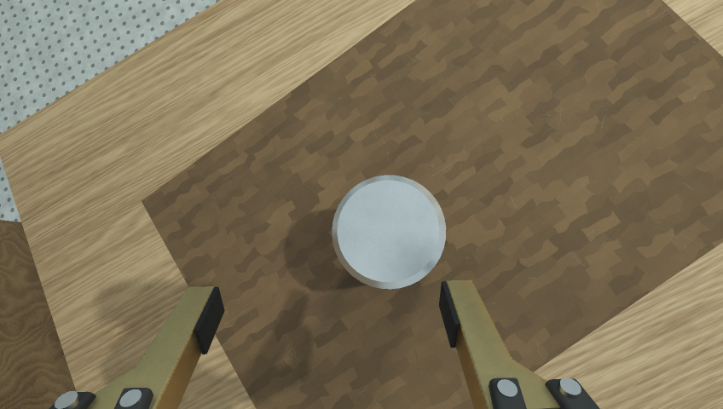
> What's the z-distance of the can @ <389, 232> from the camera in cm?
I'd estimate 21.3cm.
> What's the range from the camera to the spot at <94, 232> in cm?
It's 37.9cm away.
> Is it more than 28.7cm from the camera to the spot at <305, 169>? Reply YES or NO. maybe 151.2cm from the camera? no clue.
YES
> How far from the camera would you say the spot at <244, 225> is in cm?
It's 35.6cm away.
